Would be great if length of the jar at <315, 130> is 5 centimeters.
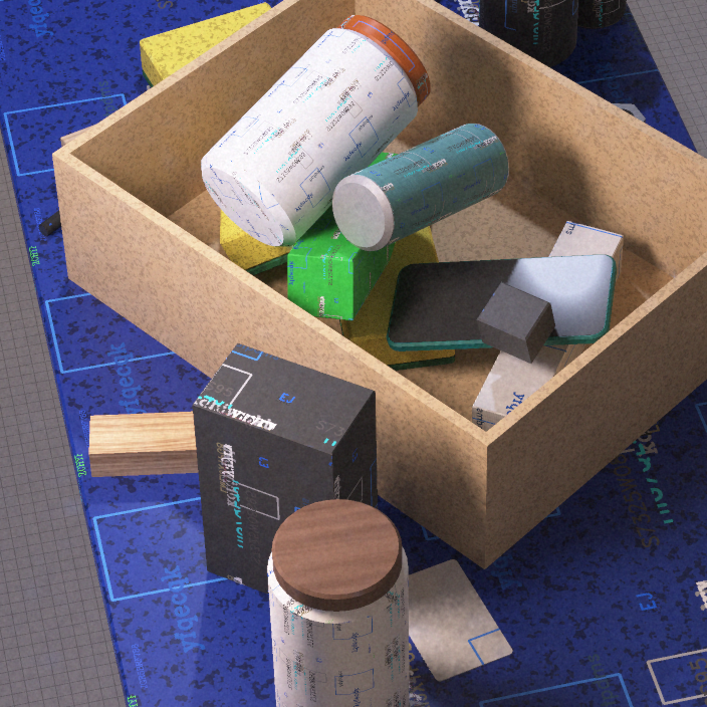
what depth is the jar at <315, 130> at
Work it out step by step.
True size: about 16.7 cm
Edge pixels: (231, 218), (403, 41)
Size in pixels = sqrt((403 - 231)^2 + (218 - 41)^2) = 247 px
Focal length: about 2800 px
Depth = focal length * true size / size in pixels = 2800 * 16.7 / 247 = 189.3 cm
